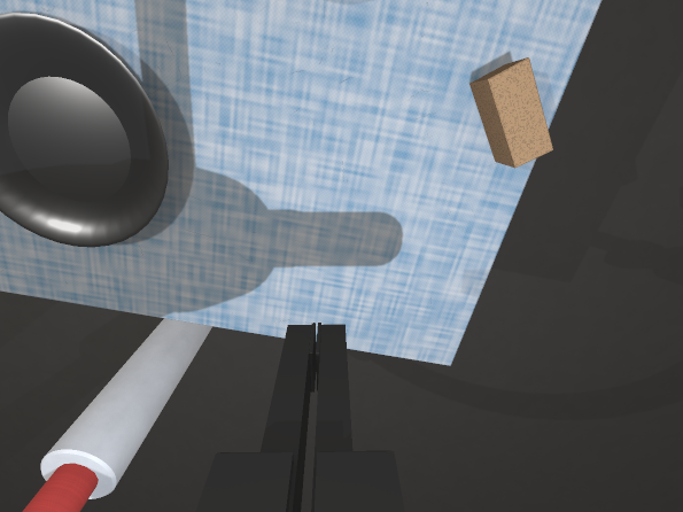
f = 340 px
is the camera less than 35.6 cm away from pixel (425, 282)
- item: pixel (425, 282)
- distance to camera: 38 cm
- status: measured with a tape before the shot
no

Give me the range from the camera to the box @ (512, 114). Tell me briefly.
That's 27.2 cm.

